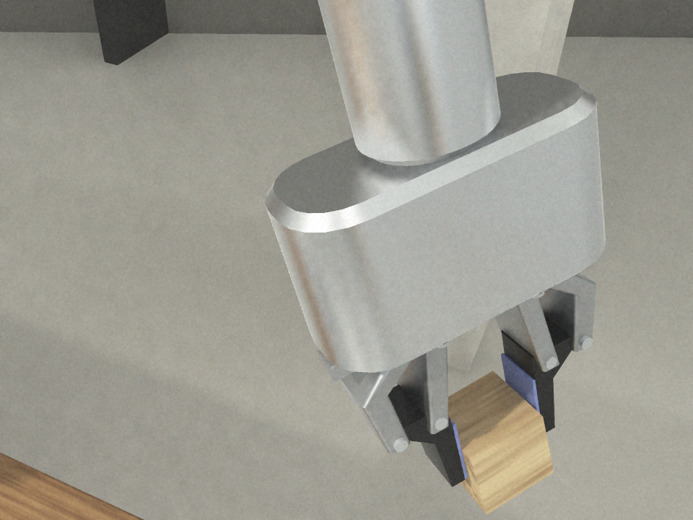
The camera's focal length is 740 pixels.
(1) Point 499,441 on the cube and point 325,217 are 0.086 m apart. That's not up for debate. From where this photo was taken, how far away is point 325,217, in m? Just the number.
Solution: 0.137
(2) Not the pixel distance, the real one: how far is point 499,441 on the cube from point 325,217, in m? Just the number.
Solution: 0.086
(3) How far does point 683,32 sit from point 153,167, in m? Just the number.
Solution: 1.602
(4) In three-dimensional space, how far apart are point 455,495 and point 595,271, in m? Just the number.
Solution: 0.565
